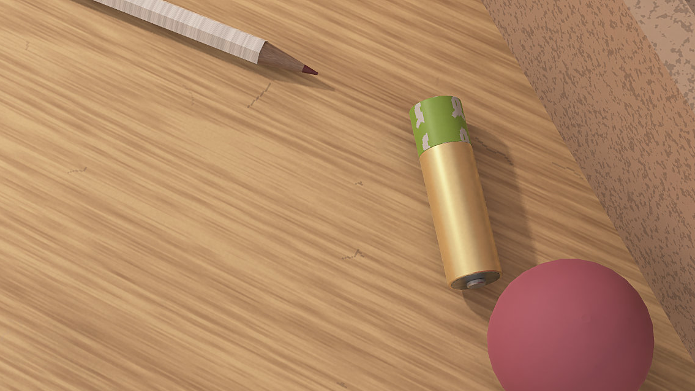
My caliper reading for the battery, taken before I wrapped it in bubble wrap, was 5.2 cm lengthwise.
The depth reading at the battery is 33.9 cm.
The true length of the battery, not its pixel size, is 5.2 cm.
